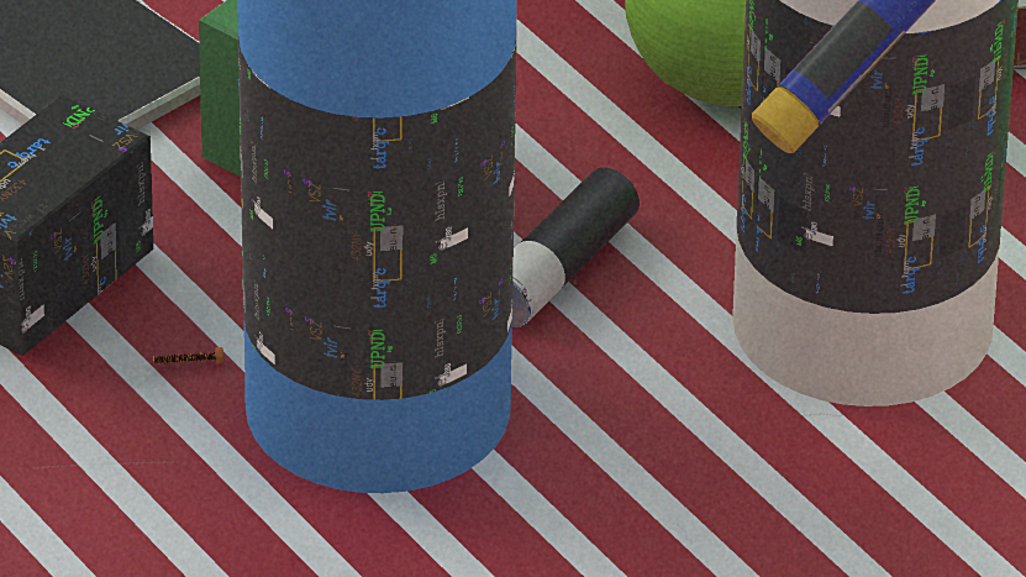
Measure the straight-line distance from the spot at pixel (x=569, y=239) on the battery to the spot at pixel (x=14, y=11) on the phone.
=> 24 centimeters.
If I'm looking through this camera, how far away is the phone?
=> 219 centimeters.
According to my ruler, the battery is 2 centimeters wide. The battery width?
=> 2 centimeters.
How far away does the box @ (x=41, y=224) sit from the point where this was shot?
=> 194 centimeters.
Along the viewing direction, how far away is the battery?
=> 199 centimeters.
